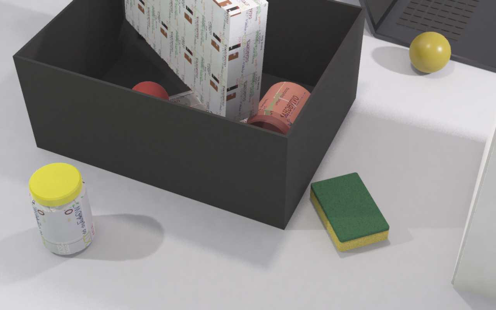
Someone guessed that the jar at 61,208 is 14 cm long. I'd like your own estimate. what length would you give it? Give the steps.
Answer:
Depth ≈ 101.2 cm
Edge pixels: (50, 163), (72, 253)
Size in the image = √((72 − 50)² + (253 − 163)²) = 93 px
Focal length ≈ 790 px
Real size = depth × size in the image ÷ focal length = 101.2 × 93 ÷ 790 = 11.9 cm
